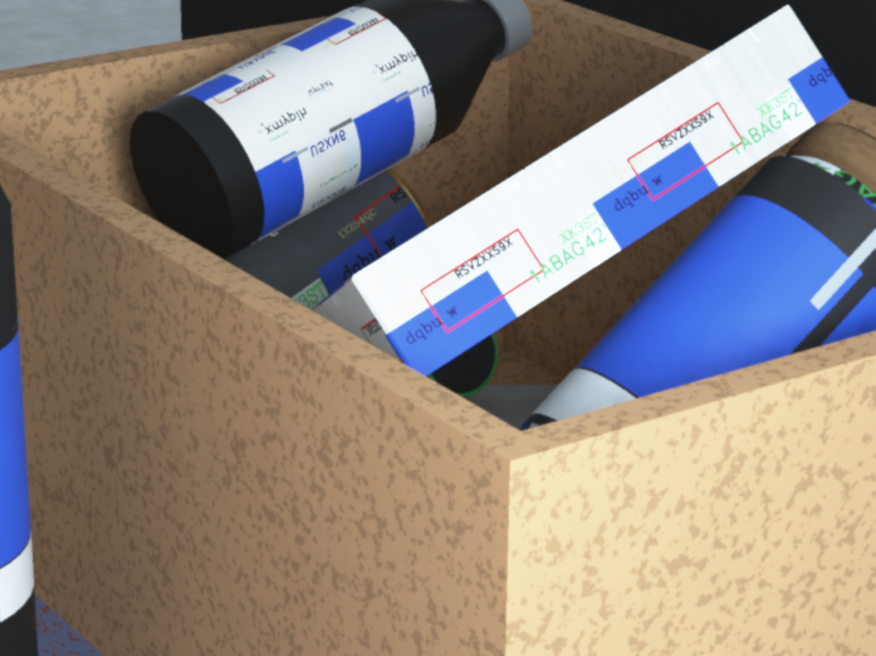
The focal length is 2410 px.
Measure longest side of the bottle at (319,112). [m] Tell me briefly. Estimated 0.175 meters.
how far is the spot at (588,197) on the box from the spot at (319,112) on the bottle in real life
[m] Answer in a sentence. The distance is about 0.194 meters.
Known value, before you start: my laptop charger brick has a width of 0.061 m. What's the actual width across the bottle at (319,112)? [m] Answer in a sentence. It measures about 0.062 meters.
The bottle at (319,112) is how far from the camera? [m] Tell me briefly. Approximately 0.904 meters.
